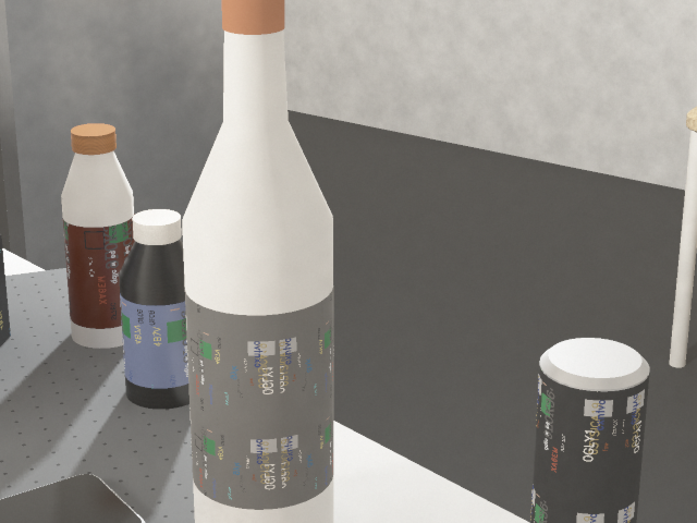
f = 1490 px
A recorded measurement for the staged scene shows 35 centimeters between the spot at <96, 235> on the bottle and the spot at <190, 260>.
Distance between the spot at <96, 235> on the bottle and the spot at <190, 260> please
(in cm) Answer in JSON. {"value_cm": 35}
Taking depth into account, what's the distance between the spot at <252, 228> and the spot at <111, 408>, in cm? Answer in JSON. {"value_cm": 35.1}
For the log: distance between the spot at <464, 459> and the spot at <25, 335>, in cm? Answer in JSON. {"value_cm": 165.3}
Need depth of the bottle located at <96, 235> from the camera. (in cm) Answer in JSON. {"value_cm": 123.1}
